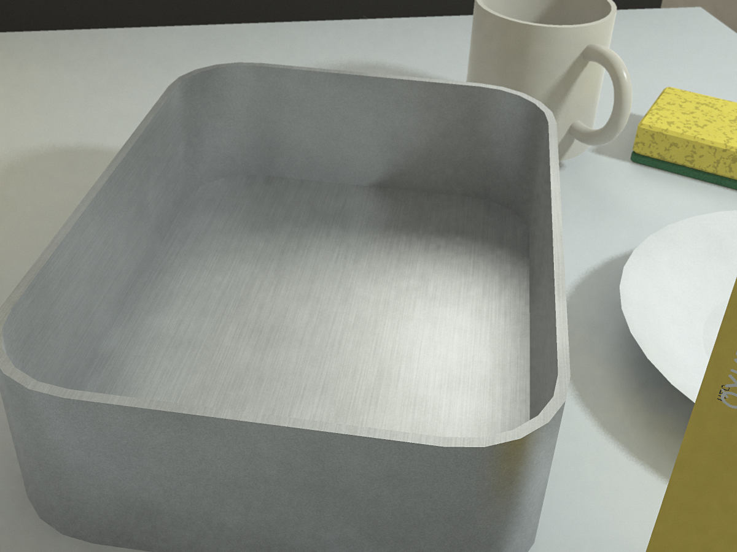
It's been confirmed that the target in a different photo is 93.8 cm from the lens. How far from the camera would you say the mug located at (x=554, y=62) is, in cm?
53.4 cm.
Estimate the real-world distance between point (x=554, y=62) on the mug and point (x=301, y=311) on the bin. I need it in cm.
21.7 cm.
